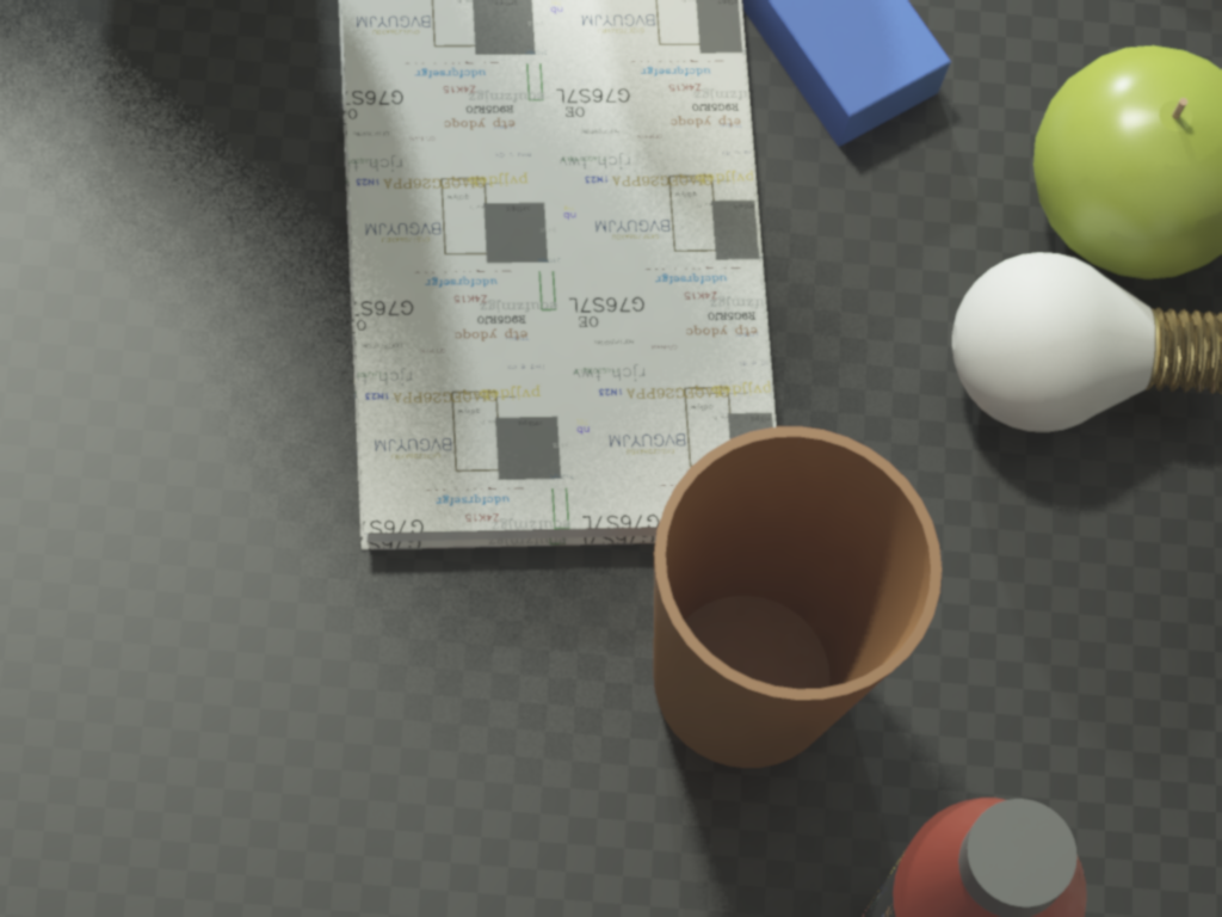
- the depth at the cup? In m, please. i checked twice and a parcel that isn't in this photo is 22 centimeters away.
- It's about 1.2 meters away.
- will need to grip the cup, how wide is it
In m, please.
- Approximately 0.08 meters.
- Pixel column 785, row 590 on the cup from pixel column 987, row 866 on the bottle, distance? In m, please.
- That's roughly 0.166 meters.
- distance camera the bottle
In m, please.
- It's about 1.057 meters away.
